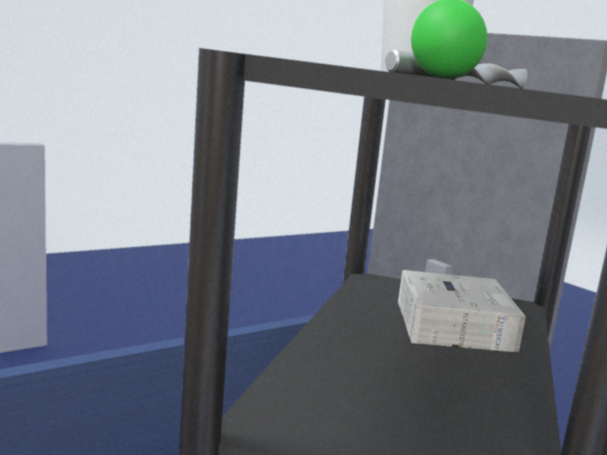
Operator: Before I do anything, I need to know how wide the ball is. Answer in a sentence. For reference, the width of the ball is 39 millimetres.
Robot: The span of the ball from edge to edge is 39 millimetres.
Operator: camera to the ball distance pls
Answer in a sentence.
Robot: The depth of the ball is 357 millimetres.
